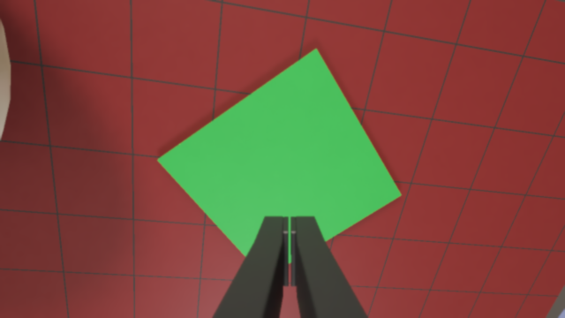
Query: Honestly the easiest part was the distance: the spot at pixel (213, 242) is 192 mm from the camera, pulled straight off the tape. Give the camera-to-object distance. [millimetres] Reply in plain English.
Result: The depth at the spot at pixel (213, 242) is 192 mm.
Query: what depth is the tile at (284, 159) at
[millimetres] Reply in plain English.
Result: The distance between the lens and the tile at (284, 159) is 174 mm.
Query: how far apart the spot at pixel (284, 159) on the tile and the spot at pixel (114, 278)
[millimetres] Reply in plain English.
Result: Going straight from the spot at pixel (284, 159) on the tile to the spot at pixel (114, 278) covers 130 mm.
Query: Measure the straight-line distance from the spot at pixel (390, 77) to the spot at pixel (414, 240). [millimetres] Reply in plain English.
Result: As the crow flies, the spot at pixel (390, 77) to the spot at pixel (414, 240) is 109 mm.
